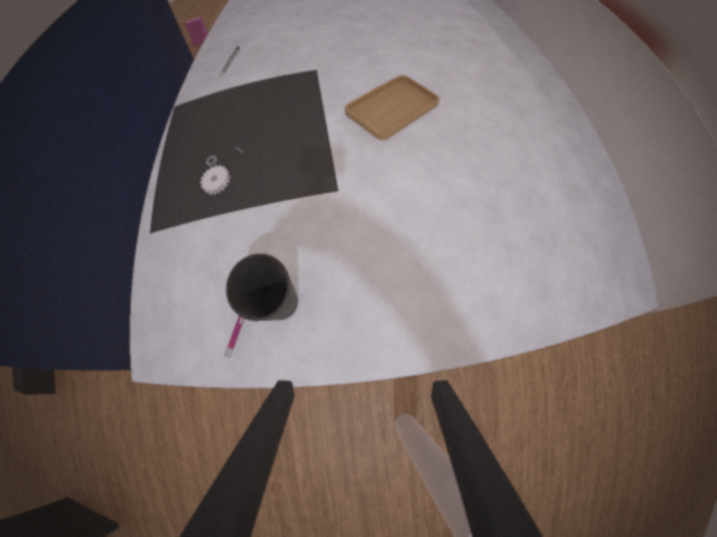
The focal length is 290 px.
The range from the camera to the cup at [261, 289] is 14.5 in.
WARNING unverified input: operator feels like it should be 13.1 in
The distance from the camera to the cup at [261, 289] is 14.5 in.
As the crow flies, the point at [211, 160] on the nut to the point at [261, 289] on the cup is 10.7 in.
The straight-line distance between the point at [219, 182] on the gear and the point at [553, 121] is 28.7 in.
